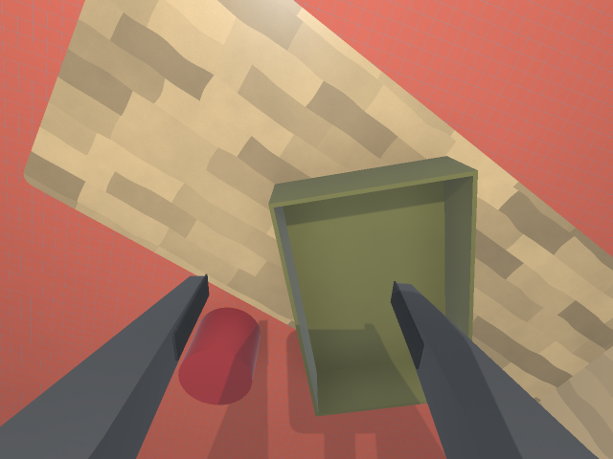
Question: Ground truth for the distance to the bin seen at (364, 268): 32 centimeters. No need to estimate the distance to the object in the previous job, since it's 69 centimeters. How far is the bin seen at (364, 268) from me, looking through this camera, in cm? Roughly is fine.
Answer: 32

